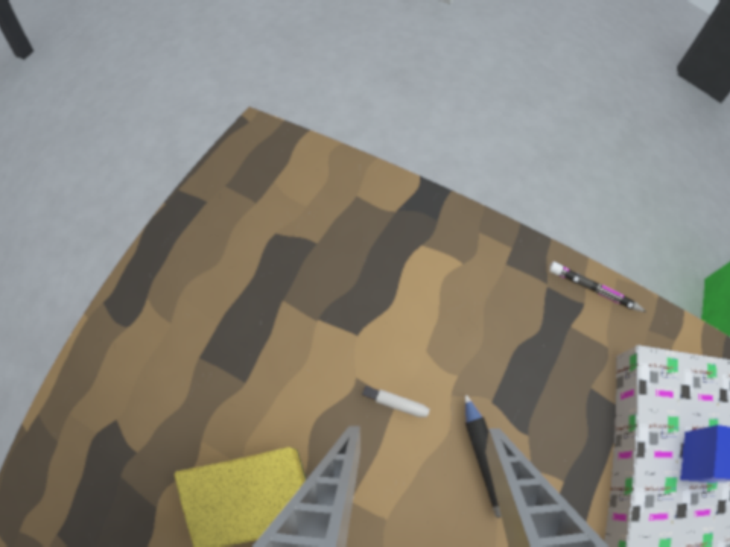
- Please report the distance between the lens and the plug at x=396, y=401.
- 325 mm.
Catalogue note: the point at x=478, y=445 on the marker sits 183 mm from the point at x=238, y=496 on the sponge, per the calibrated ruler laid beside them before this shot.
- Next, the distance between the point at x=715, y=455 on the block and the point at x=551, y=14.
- 2739 mm.
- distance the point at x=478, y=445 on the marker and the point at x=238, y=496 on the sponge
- 183 mm.
